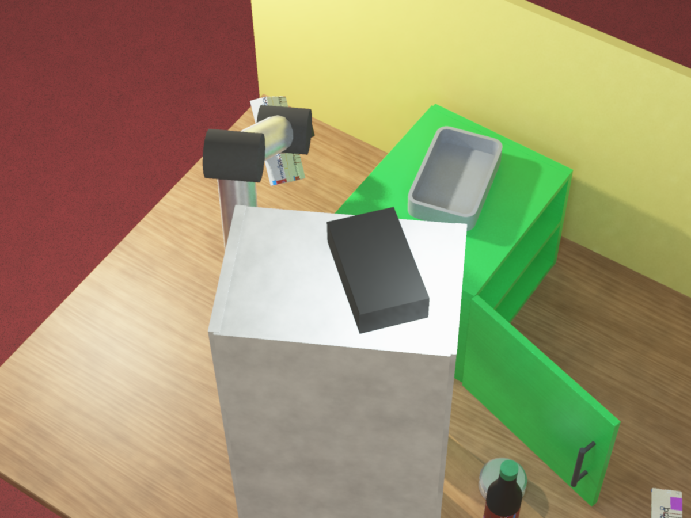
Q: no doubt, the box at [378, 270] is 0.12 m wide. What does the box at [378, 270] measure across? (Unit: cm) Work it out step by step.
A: Physical size: about 12.0 cm (given)
Answer: 12.0 cm
